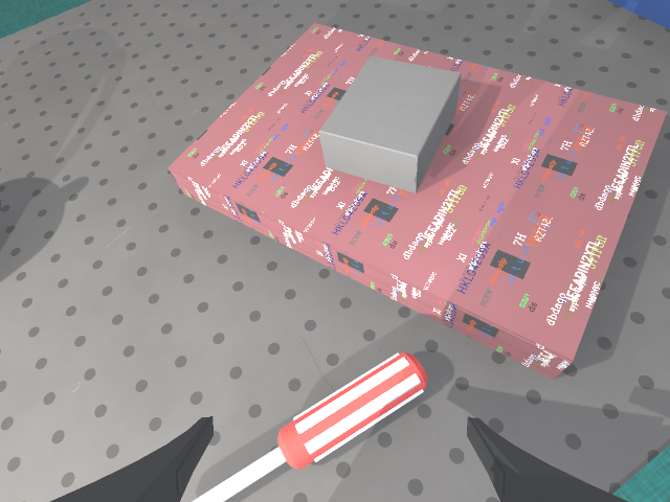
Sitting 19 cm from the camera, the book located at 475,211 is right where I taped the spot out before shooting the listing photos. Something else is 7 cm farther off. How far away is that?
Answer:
26 cm
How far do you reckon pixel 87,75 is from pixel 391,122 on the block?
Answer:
26 cm
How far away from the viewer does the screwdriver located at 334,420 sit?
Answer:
15.7 cm
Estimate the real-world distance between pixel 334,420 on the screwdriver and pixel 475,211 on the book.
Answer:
10.6 cm
